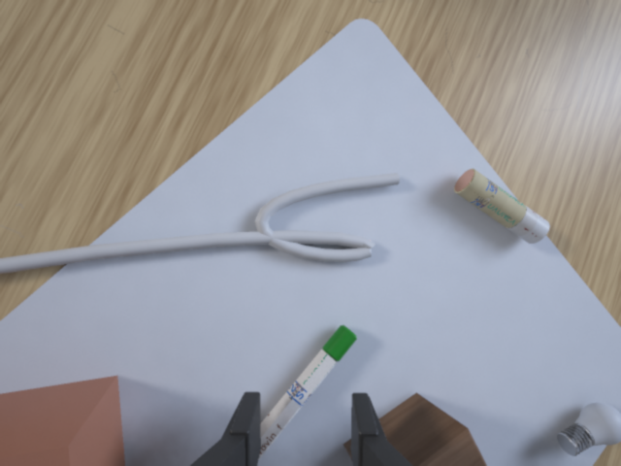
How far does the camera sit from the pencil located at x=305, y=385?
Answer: 177 millimeters.
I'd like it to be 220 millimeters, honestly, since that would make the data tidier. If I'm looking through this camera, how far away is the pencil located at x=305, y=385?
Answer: 177 millimeters.
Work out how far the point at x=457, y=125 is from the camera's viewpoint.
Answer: 211 millimeters.
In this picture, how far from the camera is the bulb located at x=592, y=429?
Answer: 207 millimeters.
